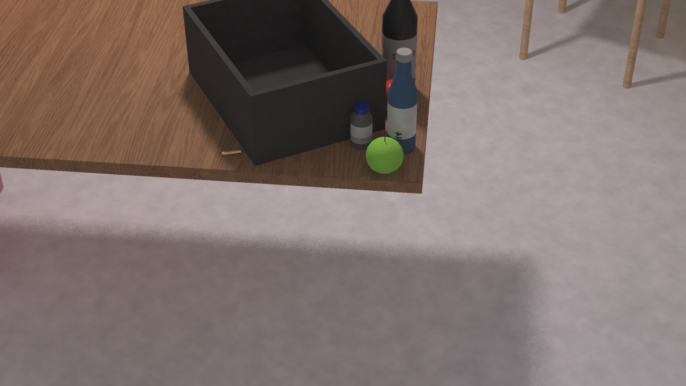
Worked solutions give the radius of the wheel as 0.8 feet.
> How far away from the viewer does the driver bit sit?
Roughly 7.7 feet.
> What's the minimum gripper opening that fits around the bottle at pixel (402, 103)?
Roughly 0.2 feet.
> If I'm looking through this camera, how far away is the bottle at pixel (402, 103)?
Roughly 7.4 feet.
